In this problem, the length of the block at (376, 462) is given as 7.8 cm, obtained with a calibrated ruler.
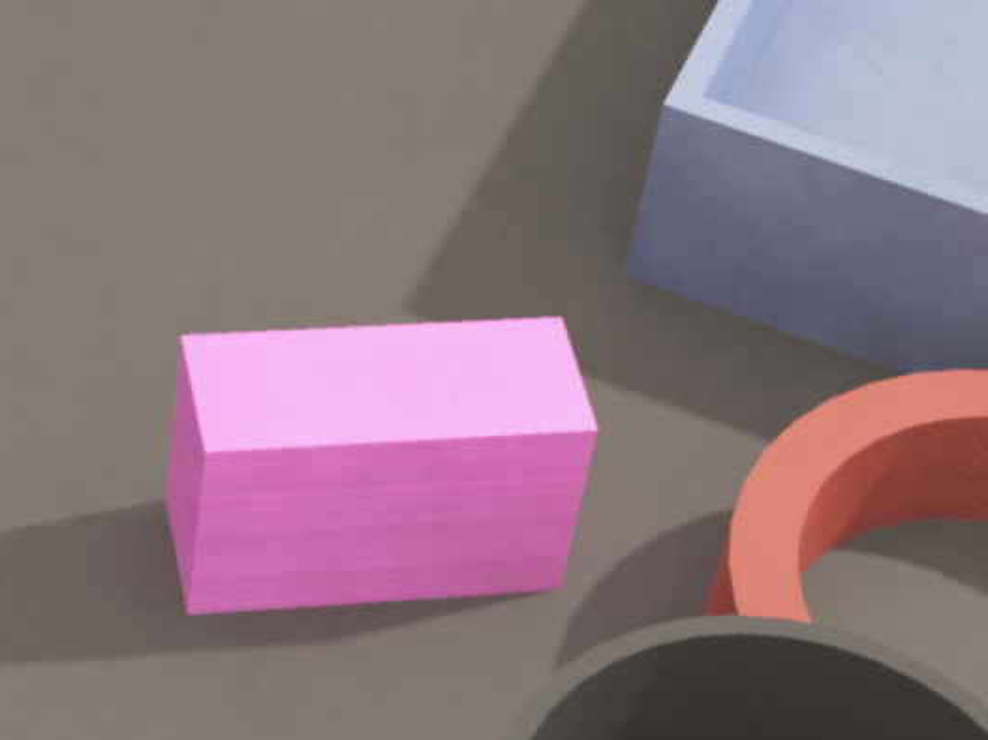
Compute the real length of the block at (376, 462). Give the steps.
Real size = 7.8 cm, as given
There's nothing to calculate: the length is 7.8 cm.
